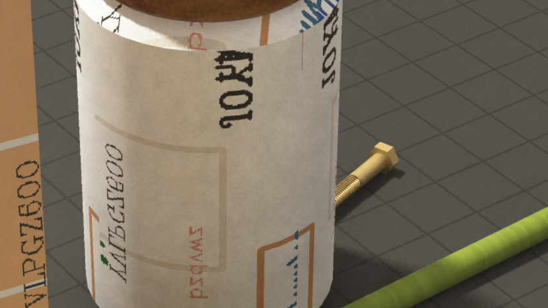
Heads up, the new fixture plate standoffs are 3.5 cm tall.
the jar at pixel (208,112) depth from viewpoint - 50.1 cm
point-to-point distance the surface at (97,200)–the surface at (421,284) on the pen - 9.1 cm
